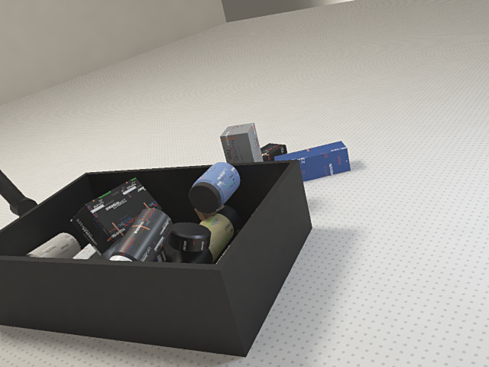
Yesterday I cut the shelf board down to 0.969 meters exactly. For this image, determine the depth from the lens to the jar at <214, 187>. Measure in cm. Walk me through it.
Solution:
True size ~ 6.9 cm
Opposite edges: (202, 176), (226, 199)
Size in the image = sqrt((226 - 202)**2 + (199 - 176)**2) = 33 px
Focal length ~ 490 px
Distance from the camera = focal length * true size / size in the image = 490 * 6.9 / 33 = 102.5 cm
